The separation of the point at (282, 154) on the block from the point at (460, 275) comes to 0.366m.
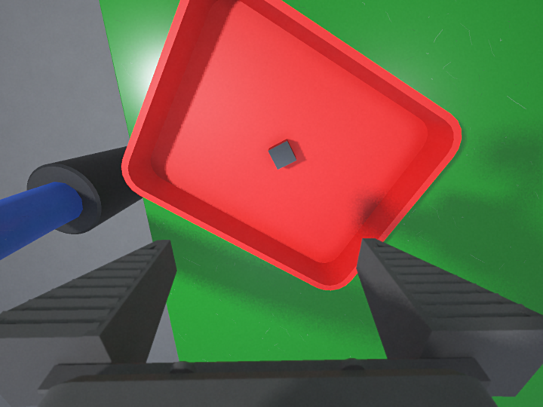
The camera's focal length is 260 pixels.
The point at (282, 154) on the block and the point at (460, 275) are 0.366m apart.
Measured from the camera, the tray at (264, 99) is 0.358m away.
